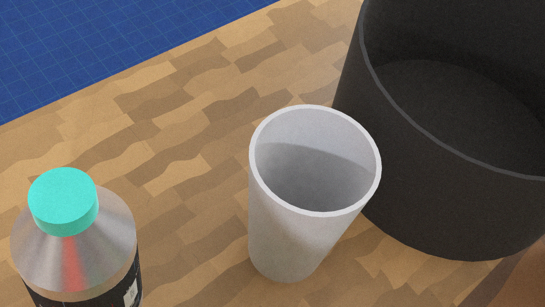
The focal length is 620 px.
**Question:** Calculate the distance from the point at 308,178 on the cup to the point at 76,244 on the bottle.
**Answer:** About 16.3cm.

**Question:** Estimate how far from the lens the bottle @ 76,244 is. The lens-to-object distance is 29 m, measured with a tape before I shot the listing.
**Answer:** It looks closer to 29cm, so I'd double-check that 29 m.

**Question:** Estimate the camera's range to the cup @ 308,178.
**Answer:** About 40.3cm.

